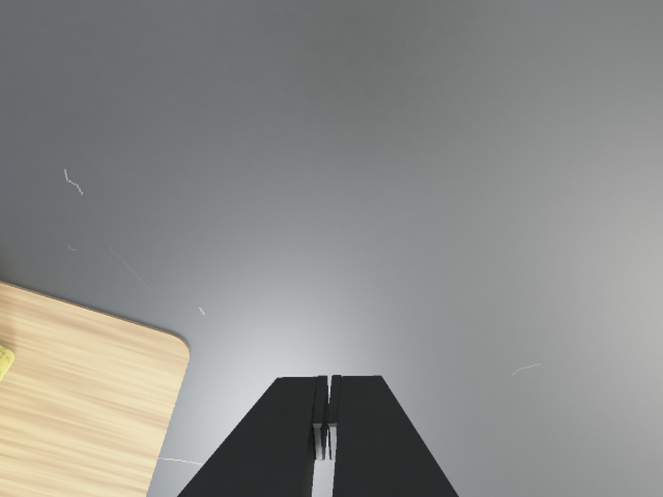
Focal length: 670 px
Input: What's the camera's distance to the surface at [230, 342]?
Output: 24.7 centimeters.
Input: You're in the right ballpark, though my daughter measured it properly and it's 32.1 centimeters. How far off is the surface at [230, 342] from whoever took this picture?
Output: 32.1 centimeters.
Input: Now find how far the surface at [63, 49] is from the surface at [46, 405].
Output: 17.7 centimeters.
